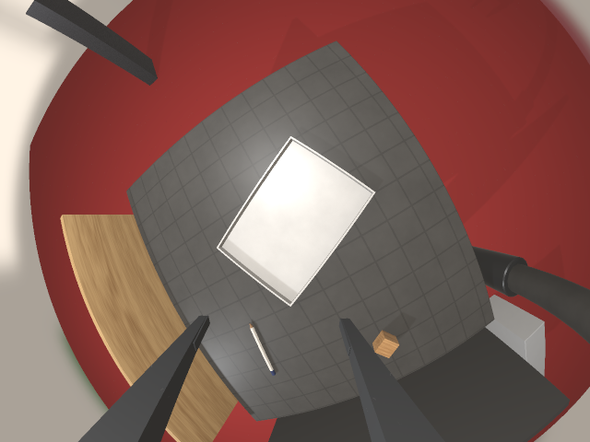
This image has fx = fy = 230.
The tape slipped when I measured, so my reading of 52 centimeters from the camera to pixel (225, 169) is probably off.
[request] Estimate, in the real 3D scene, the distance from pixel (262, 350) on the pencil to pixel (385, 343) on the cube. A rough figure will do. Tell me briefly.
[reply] 26 centimeters
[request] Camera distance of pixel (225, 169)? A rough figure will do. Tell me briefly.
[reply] Somewhere near 46 centimeters.
